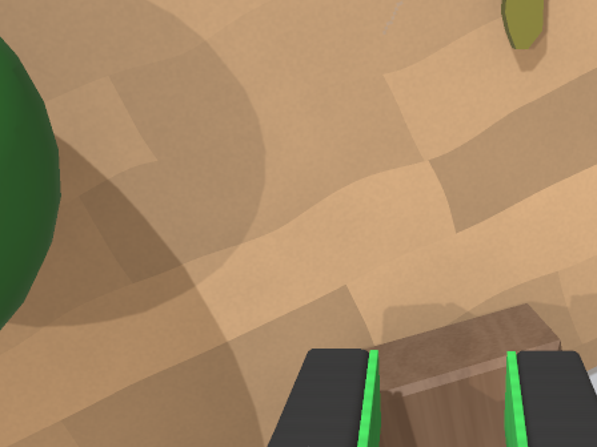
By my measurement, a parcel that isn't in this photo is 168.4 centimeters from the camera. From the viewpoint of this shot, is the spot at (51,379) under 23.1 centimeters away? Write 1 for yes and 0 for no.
1
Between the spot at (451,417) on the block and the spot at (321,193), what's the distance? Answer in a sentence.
The Euclidean distance from the spot at (451,417) on the block to the spot at (321,193) measures 4.3 centimeters.
